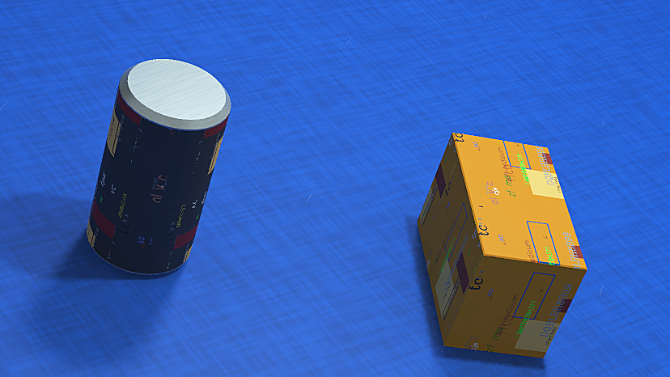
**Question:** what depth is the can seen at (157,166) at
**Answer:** 922 mm

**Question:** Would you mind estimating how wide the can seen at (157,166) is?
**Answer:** 65 mm

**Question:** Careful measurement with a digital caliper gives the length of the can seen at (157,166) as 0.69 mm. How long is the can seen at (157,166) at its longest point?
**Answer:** It looks closer to 133 mm, so I'd double-check that 0.69 mm.

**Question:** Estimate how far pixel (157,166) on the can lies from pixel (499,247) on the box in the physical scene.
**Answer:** 214 mm

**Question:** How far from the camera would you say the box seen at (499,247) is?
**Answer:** 974 mm

